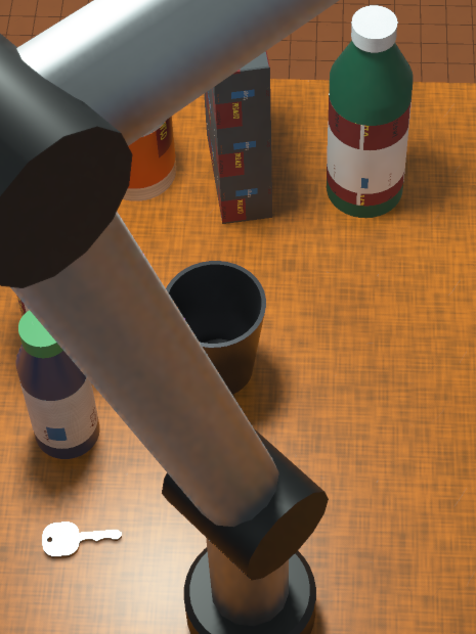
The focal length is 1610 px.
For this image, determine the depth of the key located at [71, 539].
The scene depth at the key located at [71, 539] is 1046 millimetres.
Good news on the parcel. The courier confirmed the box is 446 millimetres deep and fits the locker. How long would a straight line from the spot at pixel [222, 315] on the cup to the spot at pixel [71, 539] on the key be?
The segment joining the spot at pixel [222, 315] on the cup and the spot at pixel [71, 539] on the key has a length of 185 millimetres.
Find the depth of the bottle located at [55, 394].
The bottle located at [55, 394] sits 1012 millimetres from the camera.
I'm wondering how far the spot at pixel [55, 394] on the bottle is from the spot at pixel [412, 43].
Measured point to point, the spot at pixel [55, 394] on the bottle and the spot at pixel [412, 43] are 1204 millimetres apart.
